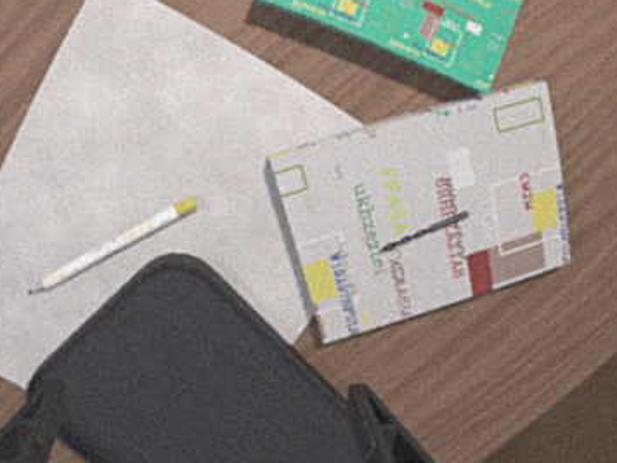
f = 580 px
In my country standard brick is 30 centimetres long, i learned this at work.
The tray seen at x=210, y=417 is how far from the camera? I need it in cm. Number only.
43
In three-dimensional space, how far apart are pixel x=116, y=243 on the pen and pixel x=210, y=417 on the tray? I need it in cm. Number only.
15.8
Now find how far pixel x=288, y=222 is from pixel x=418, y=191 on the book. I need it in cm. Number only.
9.1
